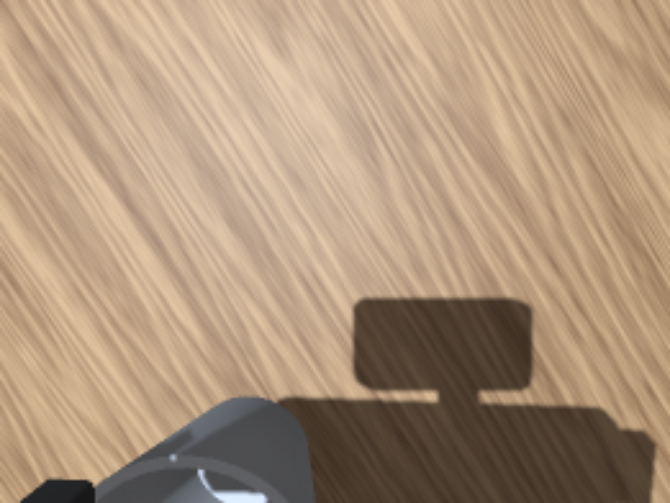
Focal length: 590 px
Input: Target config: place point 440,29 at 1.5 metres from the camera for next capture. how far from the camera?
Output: 0.224 metres.
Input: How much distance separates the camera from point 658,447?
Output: 0.225 metres.
